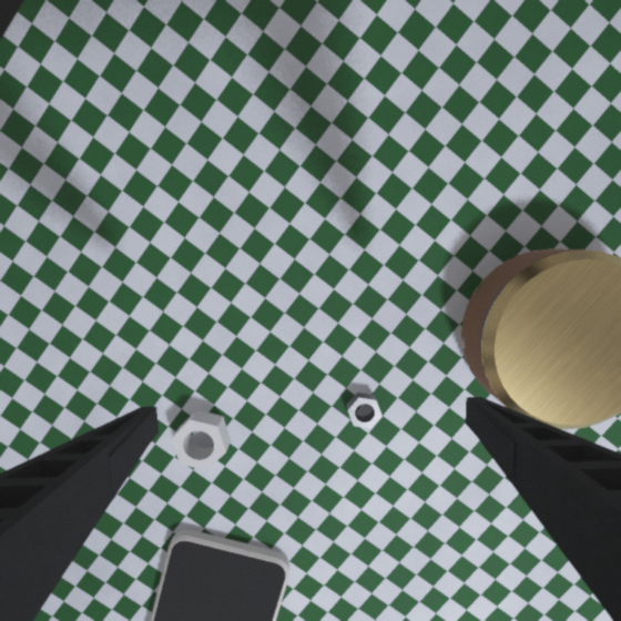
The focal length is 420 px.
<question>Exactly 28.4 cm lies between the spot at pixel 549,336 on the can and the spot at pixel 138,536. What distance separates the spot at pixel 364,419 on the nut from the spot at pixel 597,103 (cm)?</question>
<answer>22.8</answer>
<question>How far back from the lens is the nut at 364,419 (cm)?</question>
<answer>26.1</answer>
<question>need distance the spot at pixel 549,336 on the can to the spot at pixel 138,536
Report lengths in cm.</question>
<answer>28.4</answer>
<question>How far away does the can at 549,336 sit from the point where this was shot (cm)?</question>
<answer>21.6</answer>
